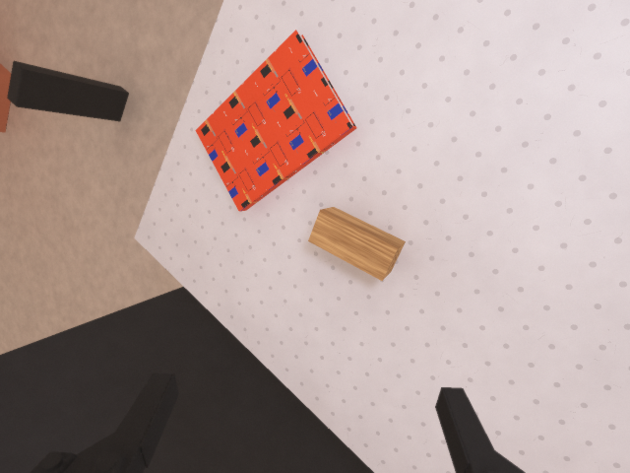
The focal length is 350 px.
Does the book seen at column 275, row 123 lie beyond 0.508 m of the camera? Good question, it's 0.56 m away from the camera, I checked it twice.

yes

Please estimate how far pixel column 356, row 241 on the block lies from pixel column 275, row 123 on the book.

about 0.234 m

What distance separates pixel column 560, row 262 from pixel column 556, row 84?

about 0.216 m

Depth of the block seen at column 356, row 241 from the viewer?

about 0.498 m

